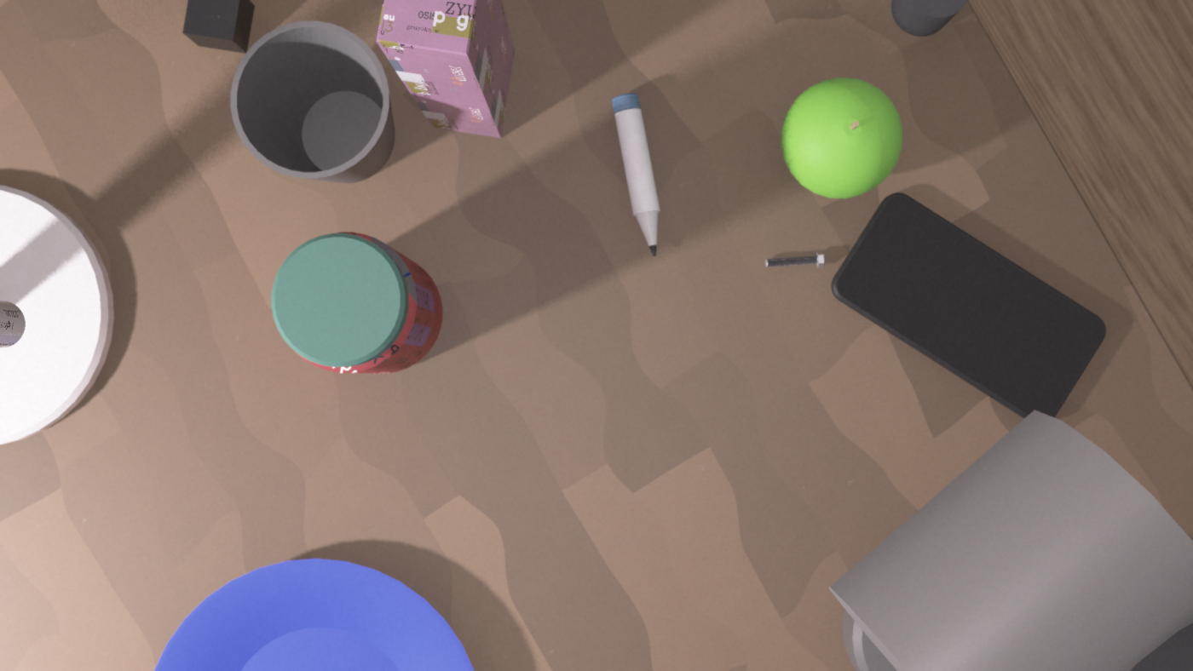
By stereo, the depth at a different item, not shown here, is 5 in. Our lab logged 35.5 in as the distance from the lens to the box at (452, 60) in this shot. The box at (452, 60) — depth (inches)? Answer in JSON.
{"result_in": 35.5}
